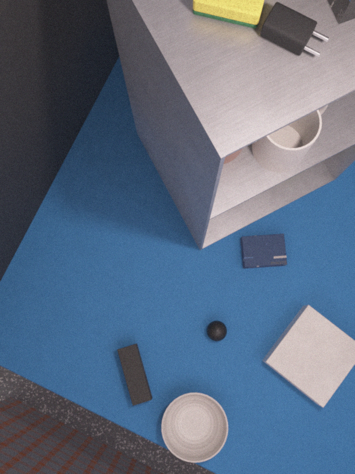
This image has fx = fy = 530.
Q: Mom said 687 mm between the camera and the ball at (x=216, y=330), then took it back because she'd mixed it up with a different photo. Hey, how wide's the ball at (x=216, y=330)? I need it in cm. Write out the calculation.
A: Distance ~ 108.4 cm
Edge pixels: (206, 330), (226, 330)
Size in pixels = 226 - 206 = 20 px
True size = distance * size in pixels / focal length = 108.4 * 20 / 530 = 4.1 cm
